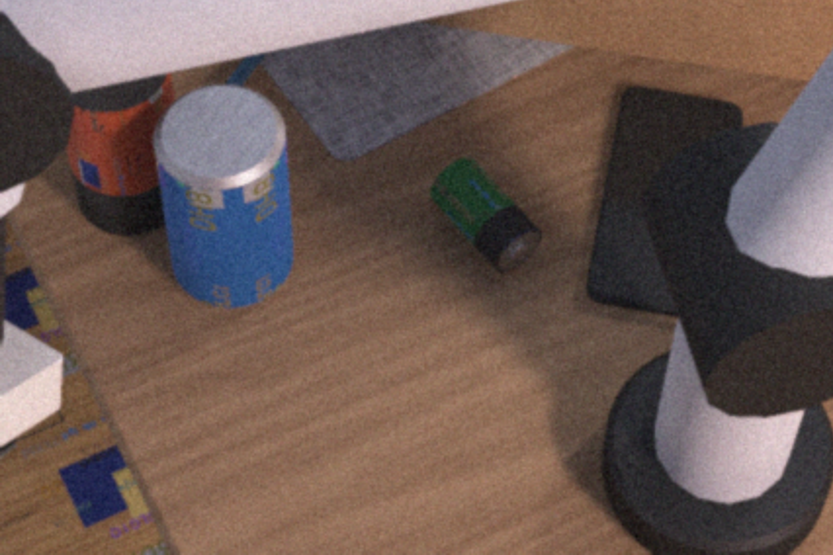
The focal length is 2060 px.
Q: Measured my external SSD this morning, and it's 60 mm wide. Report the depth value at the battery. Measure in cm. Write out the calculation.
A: Actual size ≈ 3.1 cm
Endpoints: (463, 234), (505, 196)
Size in the image = sqrt((505 - 463)^2 + (234 - 196)^2) = 57 px
Depth = focal length * actual size / size in the image = 2060 * 3.1 / 57 = 112.0 cm
